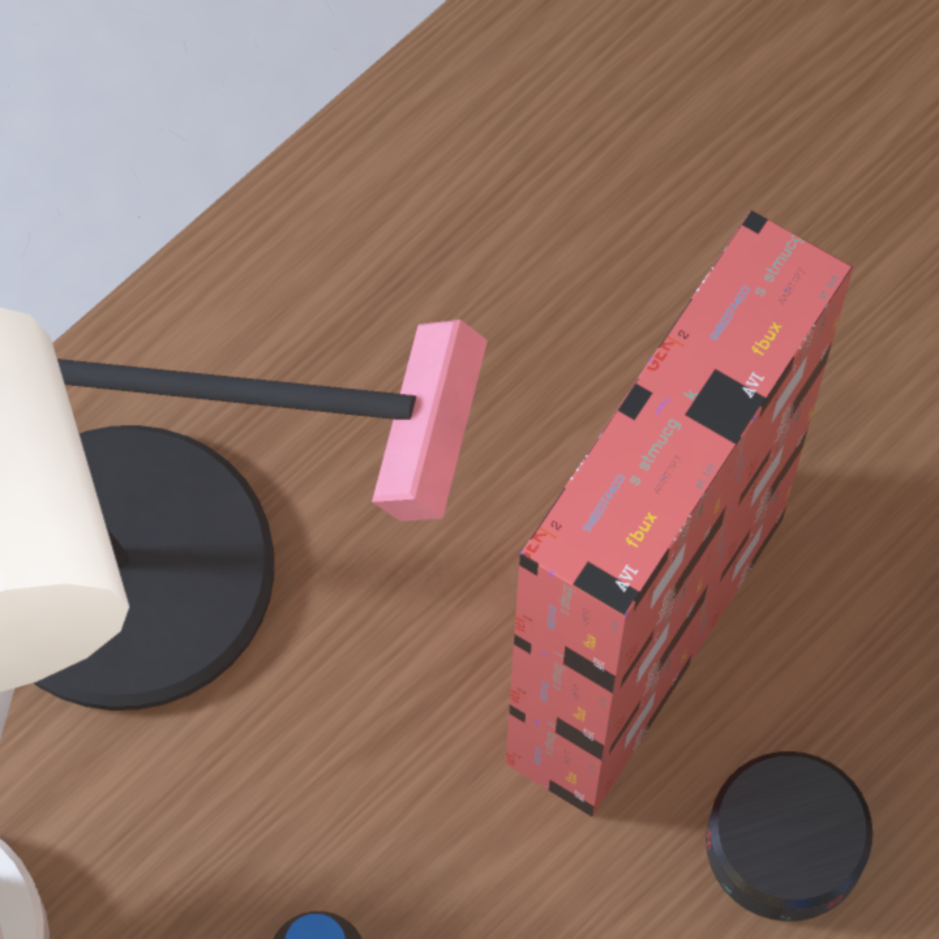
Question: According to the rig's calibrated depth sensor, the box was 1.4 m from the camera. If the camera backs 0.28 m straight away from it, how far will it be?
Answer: 1.68 m.

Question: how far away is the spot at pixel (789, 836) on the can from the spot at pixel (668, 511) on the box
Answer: Approx. 0.3 m.

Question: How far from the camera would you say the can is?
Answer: Approx. 1.64 m.

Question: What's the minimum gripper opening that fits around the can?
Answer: Approx. 0.08 m.

